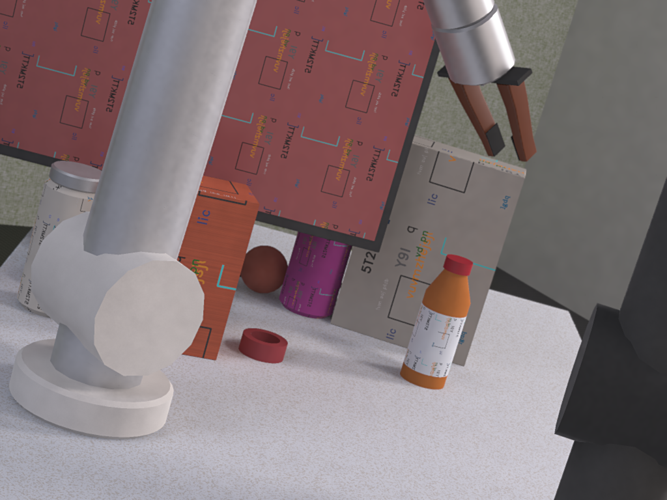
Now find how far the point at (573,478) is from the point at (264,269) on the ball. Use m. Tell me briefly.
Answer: My estimate is 0.67 metres.
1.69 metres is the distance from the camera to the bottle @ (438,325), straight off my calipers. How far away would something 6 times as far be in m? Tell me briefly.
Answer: Going by the figure you gave, it's 10.14 metres.
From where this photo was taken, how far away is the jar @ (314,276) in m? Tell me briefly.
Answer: Depth: 1.81 metres.
